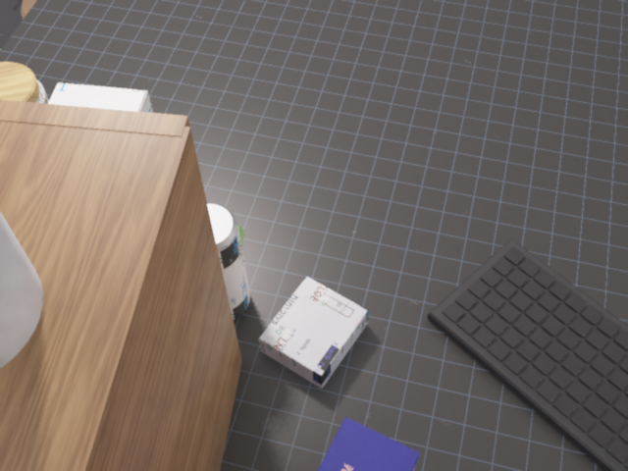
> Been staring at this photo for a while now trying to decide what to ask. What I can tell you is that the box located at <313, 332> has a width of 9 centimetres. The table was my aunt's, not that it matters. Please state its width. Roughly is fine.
9 centimetres
